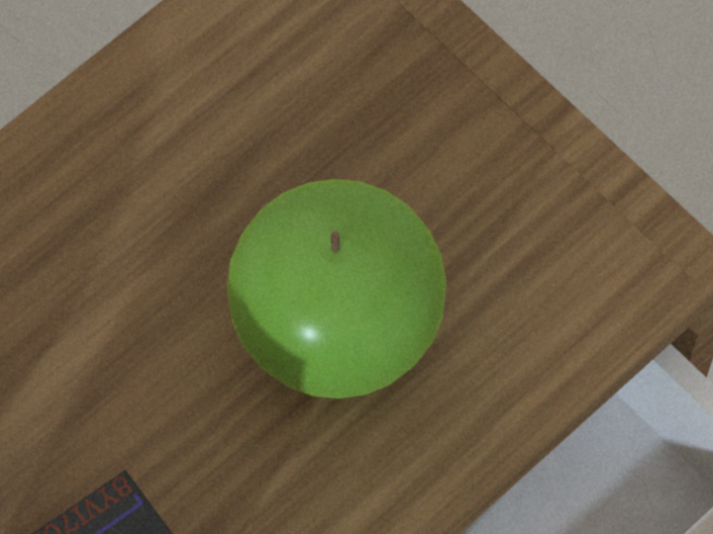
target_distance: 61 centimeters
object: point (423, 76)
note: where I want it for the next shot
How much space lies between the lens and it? roughly 84 centimeters
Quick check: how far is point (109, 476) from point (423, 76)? roughly 16 centimeters
